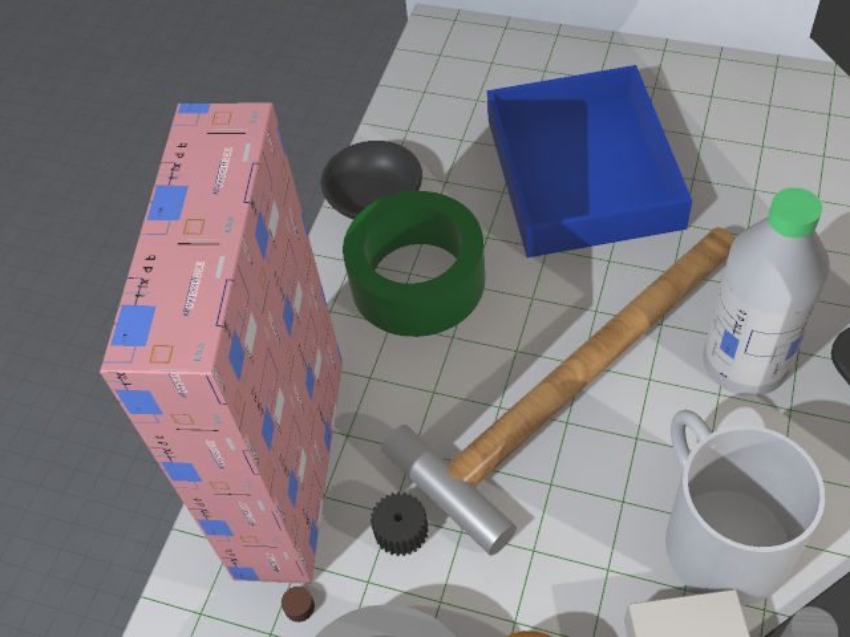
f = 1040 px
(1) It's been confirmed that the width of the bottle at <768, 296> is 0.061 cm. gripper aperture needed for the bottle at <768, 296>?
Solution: Roughly 0.061 metres. The 0.061 cm figure must have the wrong number or unit.
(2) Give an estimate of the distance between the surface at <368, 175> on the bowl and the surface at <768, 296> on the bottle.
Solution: It's about 0.383 metres.
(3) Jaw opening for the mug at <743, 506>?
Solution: Looks like 0.091 metres.
